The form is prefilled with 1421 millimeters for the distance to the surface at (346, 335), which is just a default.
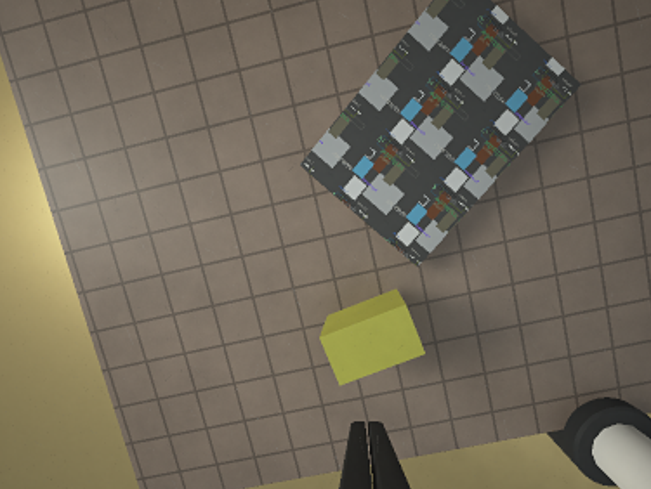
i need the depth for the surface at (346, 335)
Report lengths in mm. Around 258 millimeters
